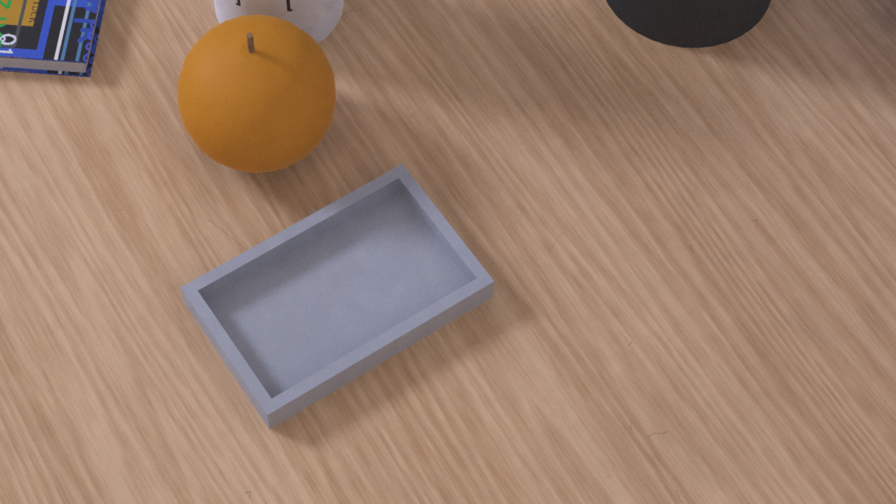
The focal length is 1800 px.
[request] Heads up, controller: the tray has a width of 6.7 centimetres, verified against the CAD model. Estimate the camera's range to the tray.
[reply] Around 70.8 centimetres.
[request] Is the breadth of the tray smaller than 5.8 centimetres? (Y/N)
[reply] N.
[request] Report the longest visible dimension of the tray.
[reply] Around 10.5 centimetres.
